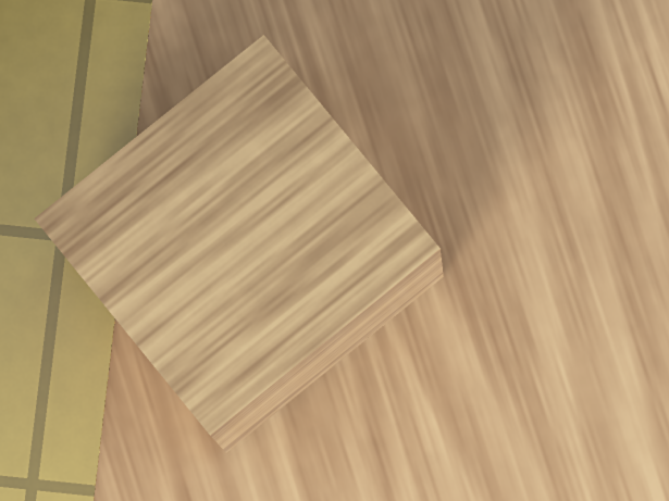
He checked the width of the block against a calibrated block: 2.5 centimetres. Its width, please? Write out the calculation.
Physical size = 2.5 cm, as given
Answer: 2.5 cm
